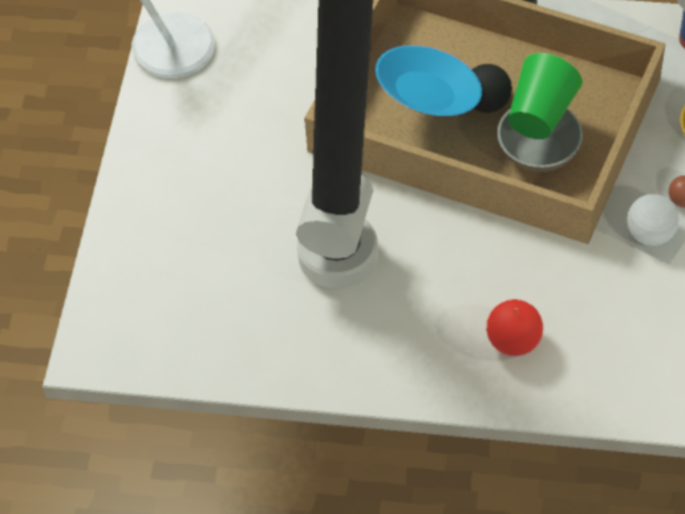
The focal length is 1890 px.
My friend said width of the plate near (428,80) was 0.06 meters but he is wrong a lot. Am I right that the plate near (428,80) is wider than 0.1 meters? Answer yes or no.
Yes.
